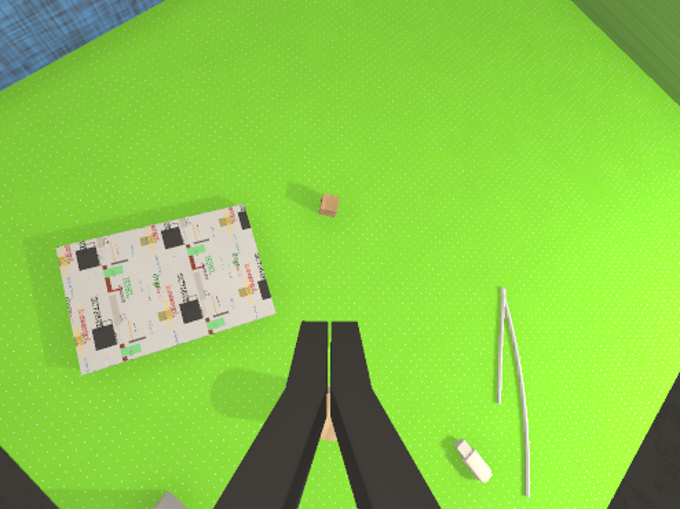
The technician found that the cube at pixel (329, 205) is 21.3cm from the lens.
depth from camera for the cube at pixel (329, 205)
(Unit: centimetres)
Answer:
21.3cm
